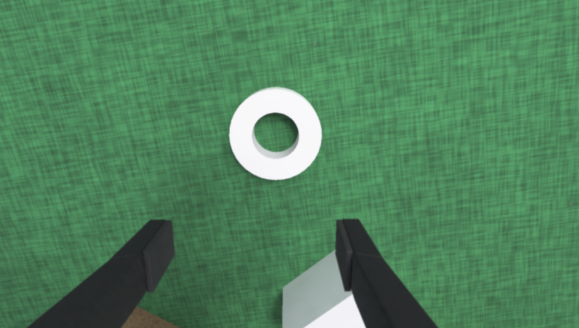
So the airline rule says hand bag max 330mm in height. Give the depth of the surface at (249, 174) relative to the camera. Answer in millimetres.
275

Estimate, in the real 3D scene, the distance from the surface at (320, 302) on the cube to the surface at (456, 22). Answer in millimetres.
208

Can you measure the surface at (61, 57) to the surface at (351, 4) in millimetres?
199

